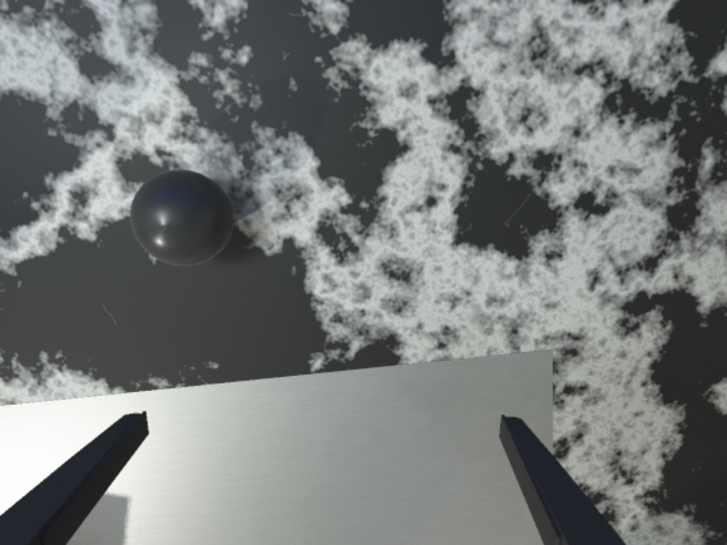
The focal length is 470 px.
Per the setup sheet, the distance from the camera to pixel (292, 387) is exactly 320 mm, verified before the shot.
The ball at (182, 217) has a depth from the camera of 237 mm.
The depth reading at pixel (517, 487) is 342 mm.
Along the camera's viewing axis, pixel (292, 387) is 320 mm out.
